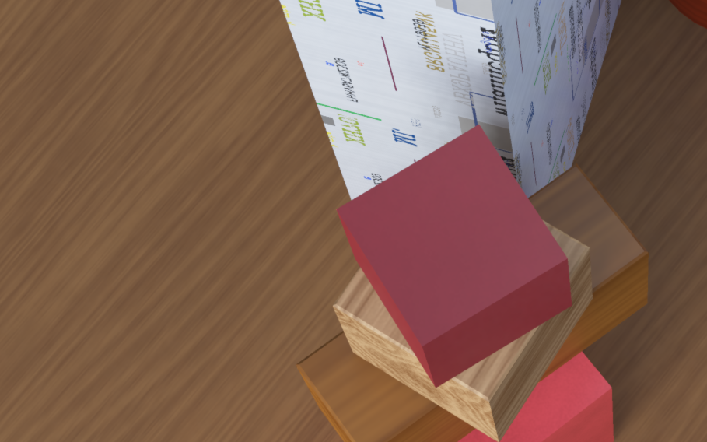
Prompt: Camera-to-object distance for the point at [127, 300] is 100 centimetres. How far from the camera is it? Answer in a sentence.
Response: In camera coordinates, the point at [127, 300] has a depth of 100 centimetres.

